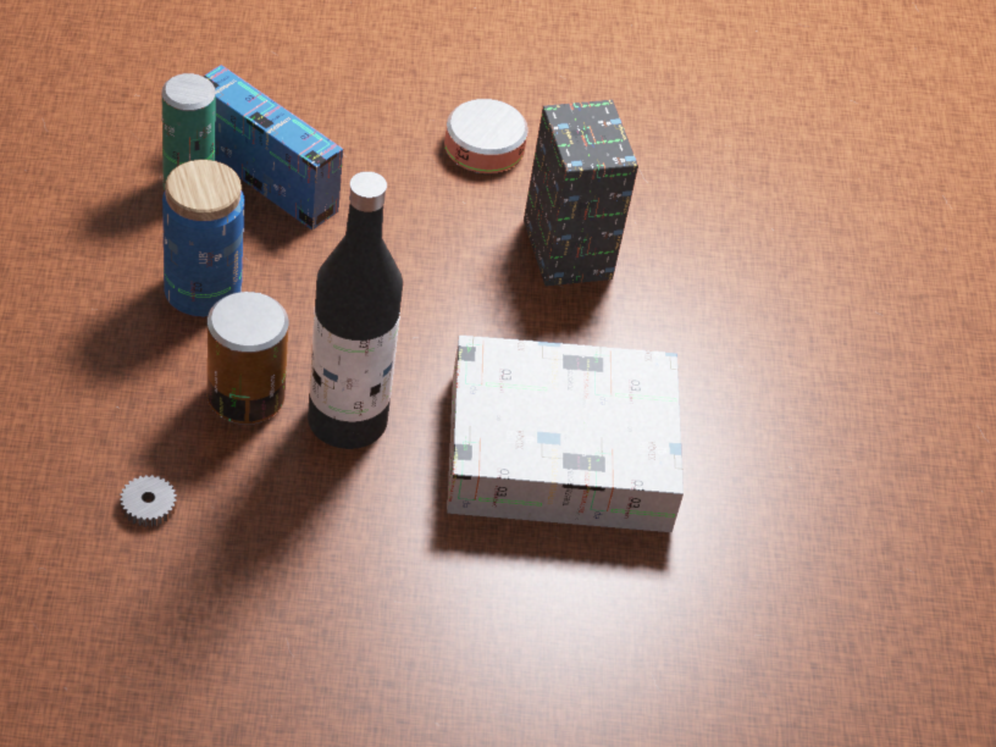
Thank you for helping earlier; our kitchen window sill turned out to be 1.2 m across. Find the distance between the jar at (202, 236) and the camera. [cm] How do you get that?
Actual size ≈ 7.4 cm
Edge pixels: (164, 238), (242, 238)
Size in the image = 242 - 164 = 78 px
Focal length ≈ 2070 px
Distance from the camera = focal length · actual size / size in the image = 2070 · 7.4 / 78 = 196.4 cm
